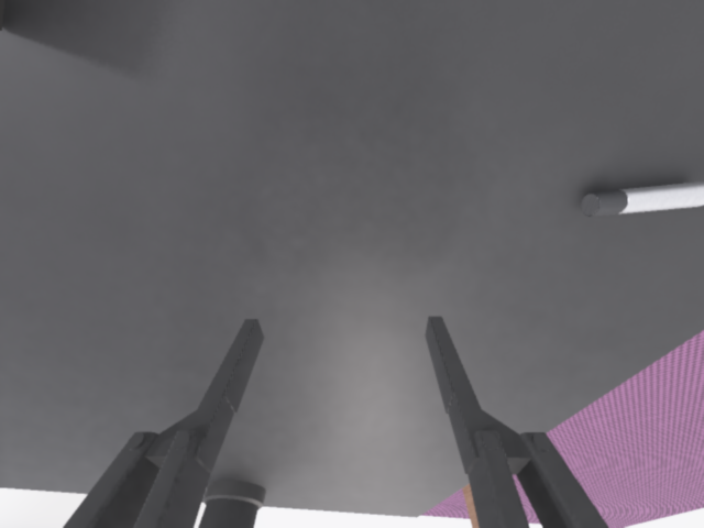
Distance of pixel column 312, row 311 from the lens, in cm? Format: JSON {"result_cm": 16.7}
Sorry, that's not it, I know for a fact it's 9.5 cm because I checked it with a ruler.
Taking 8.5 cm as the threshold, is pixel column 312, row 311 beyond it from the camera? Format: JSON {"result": true}
